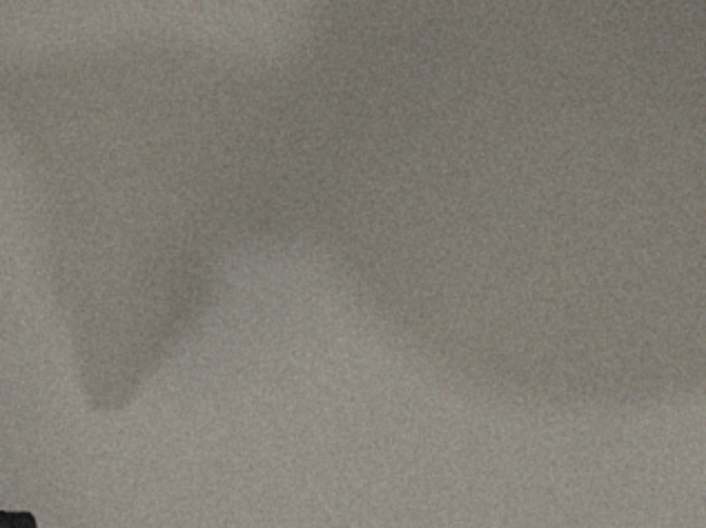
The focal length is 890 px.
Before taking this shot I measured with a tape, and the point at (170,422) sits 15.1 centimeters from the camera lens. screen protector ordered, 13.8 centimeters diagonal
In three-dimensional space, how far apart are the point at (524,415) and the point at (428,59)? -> 6.1 centimeters
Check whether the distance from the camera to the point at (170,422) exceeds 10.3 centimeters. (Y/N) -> Y
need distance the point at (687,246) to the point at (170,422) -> 8.8 centimeters
